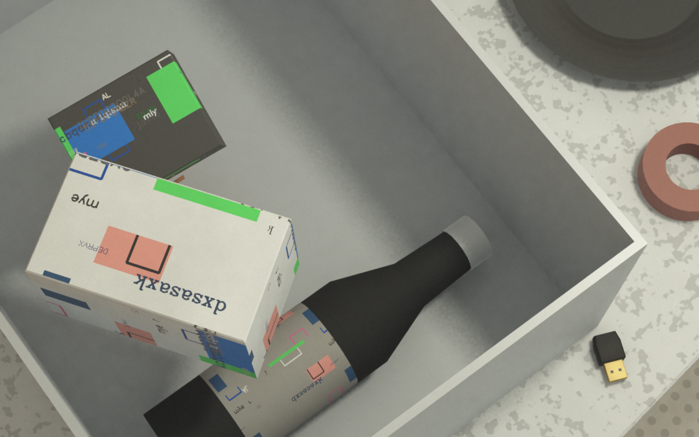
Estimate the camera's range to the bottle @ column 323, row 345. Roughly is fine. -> About 92 cm from the camera.
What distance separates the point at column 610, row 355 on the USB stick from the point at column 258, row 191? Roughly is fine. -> Roughly 25 cm.
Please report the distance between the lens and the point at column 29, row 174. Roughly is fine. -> It's about 101 cm away.
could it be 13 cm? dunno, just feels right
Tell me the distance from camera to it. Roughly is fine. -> The camera is 101 cm from the point at column 29, row 174.
